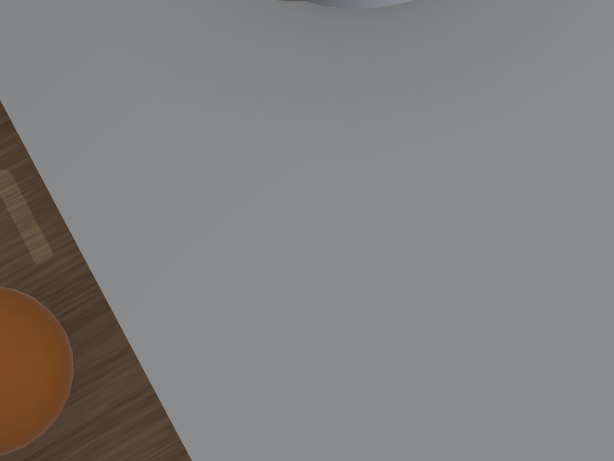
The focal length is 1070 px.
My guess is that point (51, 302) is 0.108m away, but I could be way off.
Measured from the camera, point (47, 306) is 0.563m away.
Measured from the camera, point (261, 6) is 0.269m away.
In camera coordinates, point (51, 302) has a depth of 0.564m.
